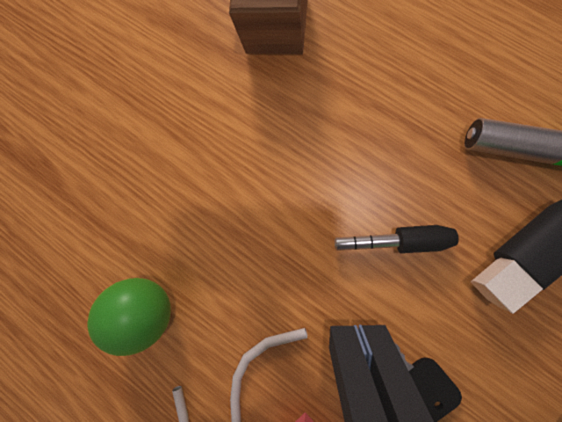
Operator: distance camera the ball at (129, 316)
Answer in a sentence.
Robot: The distance from the camera to the ball at (129, 316) is 0.115 meters.
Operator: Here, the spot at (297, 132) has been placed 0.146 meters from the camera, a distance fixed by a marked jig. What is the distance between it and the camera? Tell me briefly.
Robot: The depth of the spot at (297, 132) is 0.146 meters.
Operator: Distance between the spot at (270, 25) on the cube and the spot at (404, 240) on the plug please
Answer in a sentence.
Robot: The straight-line distance between the spot at (270, 25) on the cube and the spot at (404, 240) on the plug is 0.119 meters.
